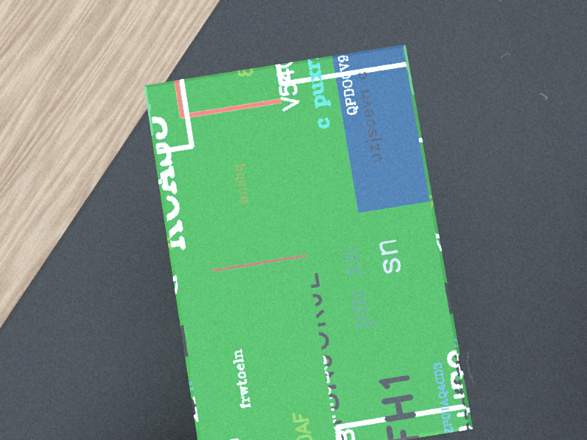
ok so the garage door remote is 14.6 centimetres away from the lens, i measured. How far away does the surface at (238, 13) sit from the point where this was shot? 47.9 centimetres
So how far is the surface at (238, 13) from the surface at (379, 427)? 21.7 centimetres
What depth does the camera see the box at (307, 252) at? 30.9 centimetres
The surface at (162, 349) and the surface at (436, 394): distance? 17.8 centimetres
